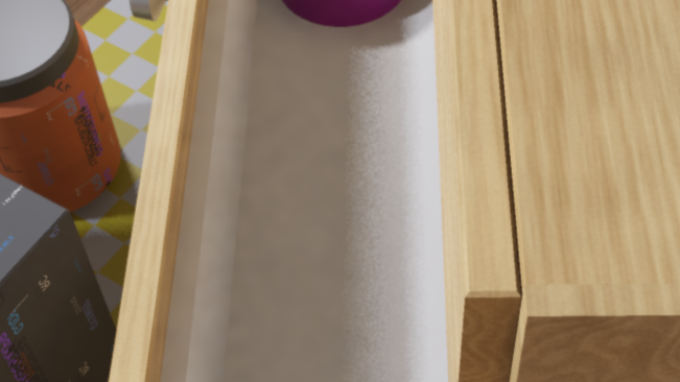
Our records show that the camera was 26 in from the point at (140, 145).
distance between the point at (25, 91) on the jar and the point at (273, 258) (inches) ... 6.3
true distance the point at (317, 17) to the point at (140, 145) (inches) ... 6.2
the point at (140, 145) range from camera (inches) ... 26
